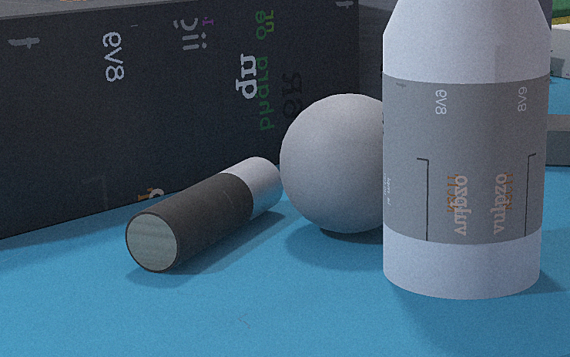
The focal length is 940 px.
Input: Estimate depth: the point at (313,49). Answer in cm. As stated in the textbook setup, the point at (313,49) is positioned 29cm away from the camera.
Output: 29cm
